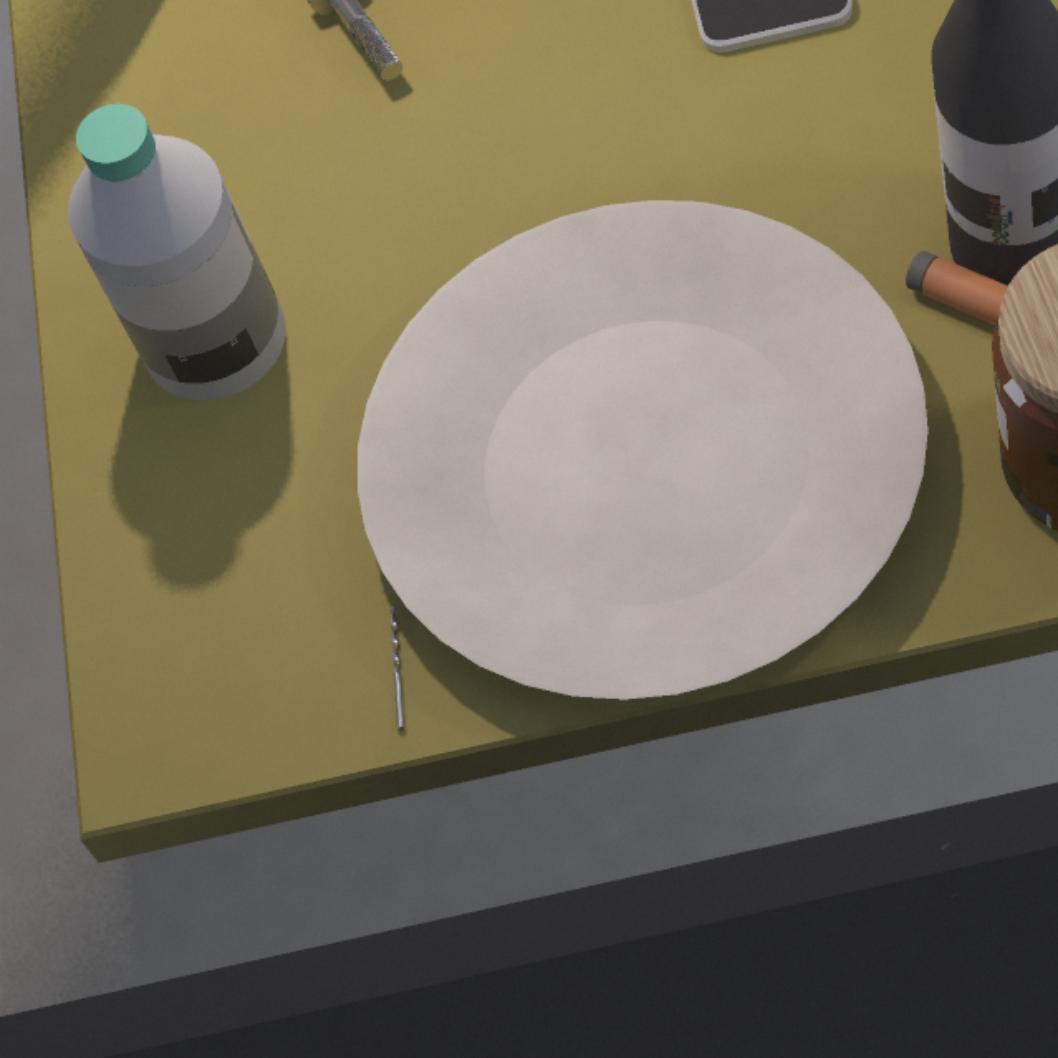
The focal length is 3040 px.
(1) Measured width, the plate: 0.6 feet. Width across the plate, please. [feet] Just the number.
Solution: 0.6
